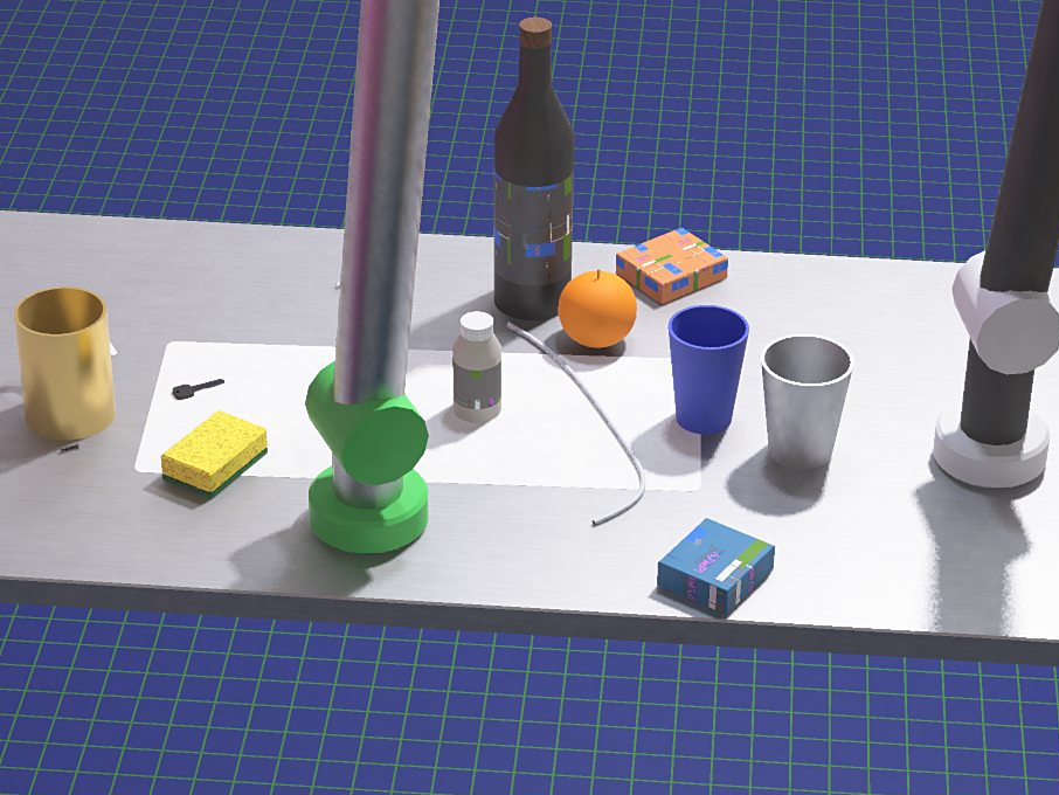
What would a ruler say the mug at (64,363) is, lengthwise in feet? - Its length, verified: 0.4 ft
0.4 ft
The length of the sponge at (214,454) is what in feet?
About 0.3 ft
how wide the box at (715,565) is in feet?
About 0.2 ft
